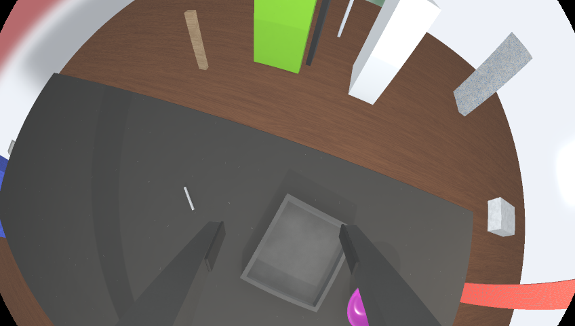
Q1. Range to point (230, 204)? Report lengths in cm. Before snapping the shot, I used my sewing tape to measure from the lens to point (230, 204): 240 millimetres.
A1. 24 cm

